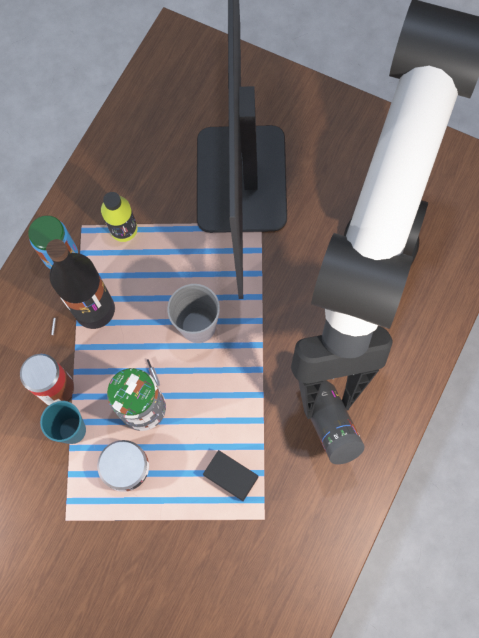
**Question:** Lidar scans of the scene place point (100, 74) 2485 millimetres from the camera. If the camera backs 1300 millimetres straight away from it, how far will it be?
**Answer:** 3785 millimetres

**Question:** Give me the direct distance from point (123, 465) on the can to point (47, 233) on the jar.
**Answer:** 425 millimetres

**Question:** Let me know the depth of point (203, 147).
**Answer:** 1695 millimetres

